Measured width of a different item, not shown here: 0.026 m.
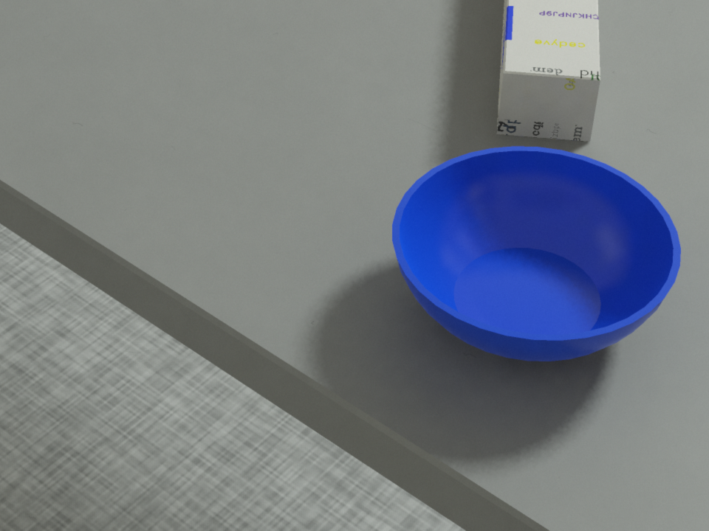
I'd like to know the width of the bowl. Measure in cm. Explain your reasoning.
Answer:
Depth ≈ 57.2 cm
Opposite edges: (396, 253), (680, 253)
Size in pixels = 680 − 396 = 284 px
Focal length ≈ 1440 px
Actual size = depth × size in pixels ÷ focal length = 57.2 × 284 ÷ 1440 = 11.3 cm
